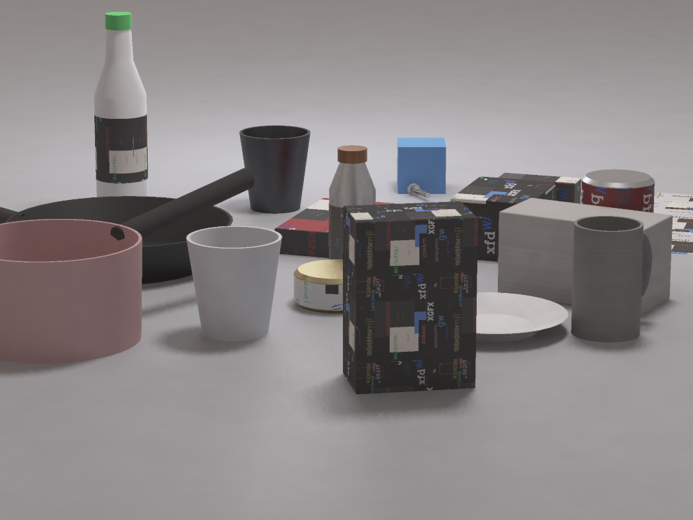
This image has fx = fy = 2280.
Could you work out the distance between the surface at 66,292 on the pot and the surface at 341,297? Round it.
Around 1 ft.
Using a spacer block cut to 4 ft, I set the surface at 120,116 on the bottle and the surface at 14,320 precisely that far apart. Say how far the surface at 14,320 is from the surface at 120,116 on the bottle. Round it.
4 ft.
